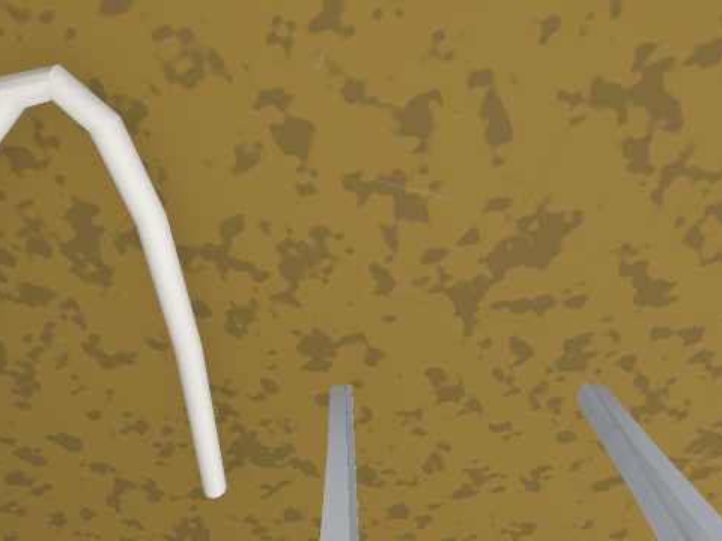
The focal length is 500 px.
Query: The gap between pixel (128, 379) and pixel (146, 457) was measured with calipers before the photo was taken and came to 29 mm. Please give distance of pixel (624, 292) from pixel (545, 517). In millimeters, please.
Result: 81 mm
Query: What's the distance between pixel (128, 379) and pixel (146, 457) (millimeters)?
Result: 29 mm
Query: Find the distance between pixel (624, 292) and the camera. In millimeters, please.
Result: 119 mm
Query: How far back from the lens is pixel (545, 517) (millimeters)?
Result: 157 mm
